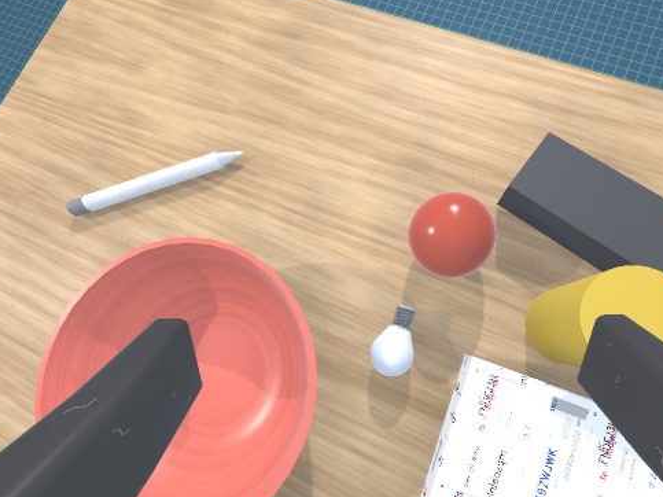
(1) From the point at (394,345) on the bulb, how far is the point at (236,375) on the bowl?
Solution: 9.6 centimeters
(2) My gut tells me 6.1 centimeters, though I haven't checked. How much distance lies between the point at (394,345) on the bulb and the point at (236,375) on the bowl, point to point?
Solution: 9.6 centimeters
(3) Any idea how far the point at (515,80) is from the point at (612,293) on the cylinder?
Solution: 15.9 centimeters
